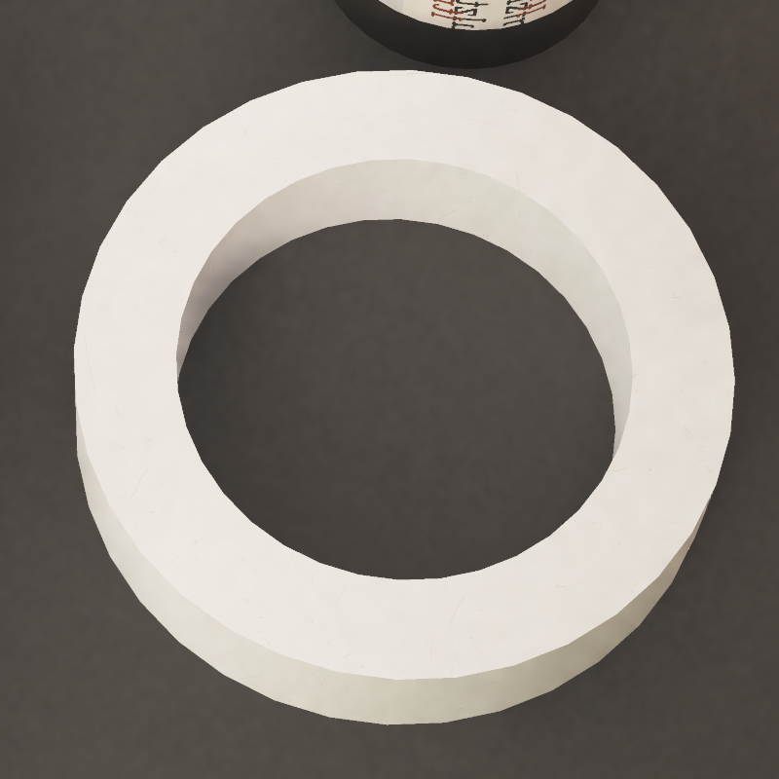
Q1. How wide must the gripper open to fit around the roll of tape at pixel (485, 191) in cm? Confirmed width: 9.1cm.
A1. 9.1cm

